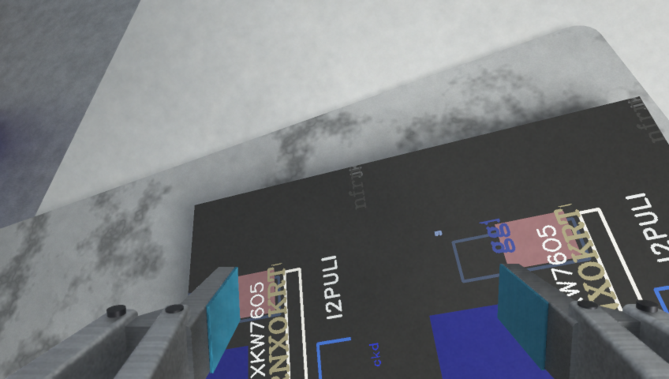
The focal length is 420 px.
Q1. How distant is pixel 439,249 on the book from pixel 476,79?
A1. about 118 mm

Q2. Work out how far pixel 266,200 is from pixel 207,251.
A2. about 44 mm

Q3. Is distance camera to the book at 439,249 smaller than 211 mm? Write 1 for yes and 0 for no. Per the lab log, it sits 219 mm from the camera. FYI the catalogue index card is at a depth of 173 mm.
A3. 0

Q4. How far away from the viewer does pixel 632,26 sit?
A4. about 266 mm

